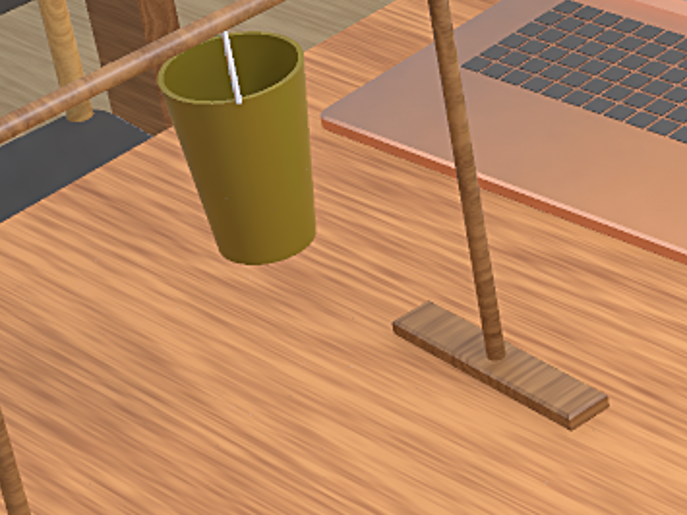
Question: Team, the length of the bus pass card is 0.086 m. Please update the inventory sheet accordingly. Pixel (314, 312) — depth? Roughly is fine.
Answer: 1.7 m

